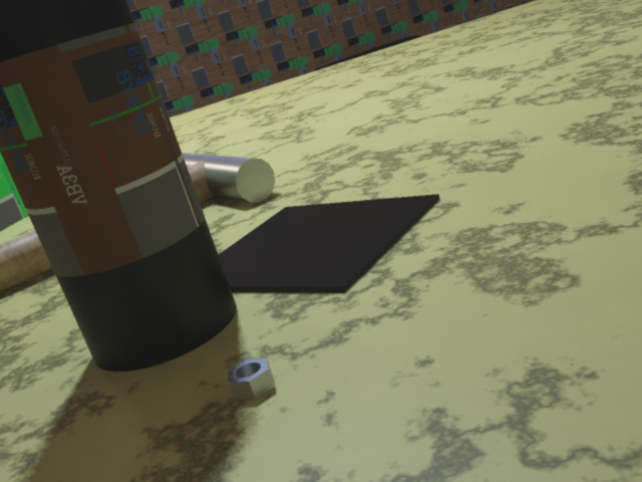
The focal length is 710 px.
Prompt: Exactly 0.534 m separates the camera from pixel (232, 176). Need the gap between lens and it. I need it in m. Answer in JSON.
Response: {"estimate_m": 0.534}

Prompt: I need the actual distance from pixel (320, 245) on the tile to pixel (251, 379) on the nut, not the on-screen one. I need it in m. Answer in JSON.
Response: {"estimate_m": 0.143}

